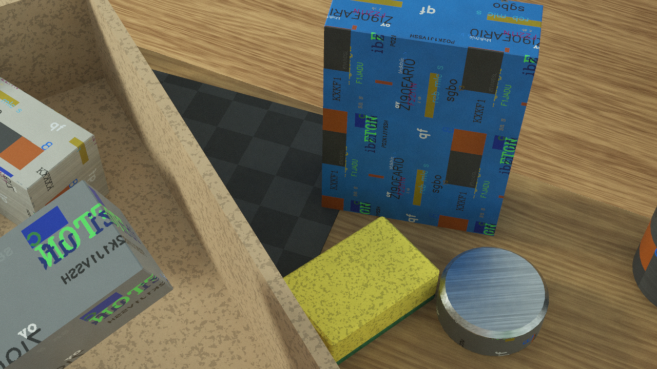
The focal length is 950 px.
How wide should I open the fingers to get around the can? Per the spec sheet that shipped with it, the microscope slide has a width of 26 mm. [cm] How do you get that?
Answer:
Depth ≈ 72.9 cm
Opposite edges: (438, 285), (544, 317)
Apparent size = √((544 - 438)² + (317 - 285)²) = 111 px
Actual size = depth · apparent size / focal length = 72.9 · 111 / 950 = 8.5 cm
